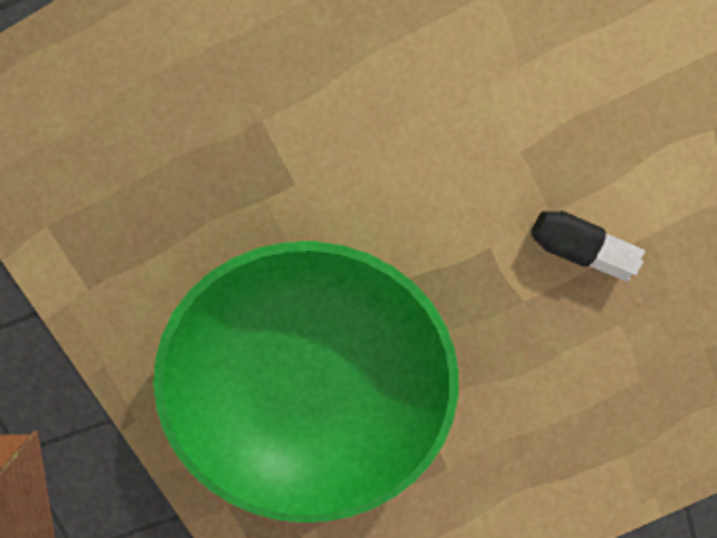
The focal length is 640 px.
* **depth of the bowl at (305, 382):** 22.2 centimeters
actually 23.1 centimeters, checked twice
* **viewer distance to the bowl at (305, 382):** 23.1 centimeters
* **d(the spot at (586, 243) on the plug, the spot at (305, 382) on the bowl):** 10.9 centimeters
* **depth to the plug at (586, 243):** 21.5 centimeters
